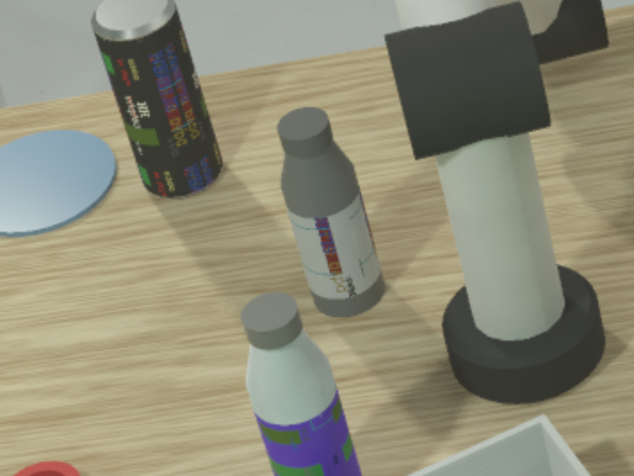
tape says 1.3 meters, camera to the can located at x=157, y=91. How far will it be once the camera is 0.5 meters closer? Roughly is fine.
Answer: 0.8 meters.
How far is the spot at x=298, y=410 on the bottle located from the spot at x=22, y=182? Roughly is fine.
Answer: 0.3 meters.
